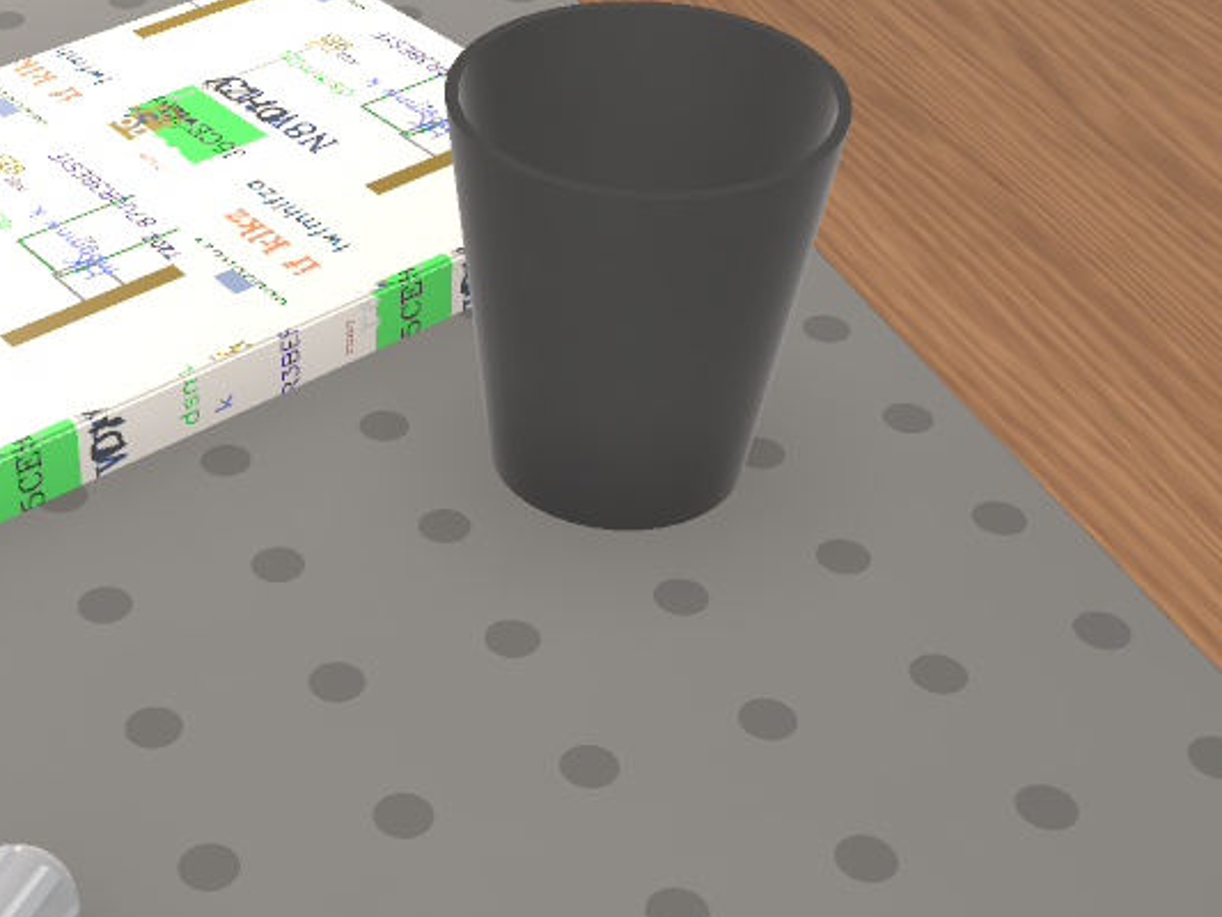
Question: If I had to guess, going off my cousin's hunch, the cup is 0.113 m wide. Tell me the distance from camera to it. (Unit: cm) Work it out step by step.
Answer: Actual span ≈ 7.6 cm
Edges: (458, 208), (792, 311)
Span in the image = √((792 - 458)² + (311 - 208)²) = 350 px
Focal length ≈ 2260 px
Distance from the camera = focal length × actual span / span in the image = 2260 × 7.6 / 350 = 49.1 cm
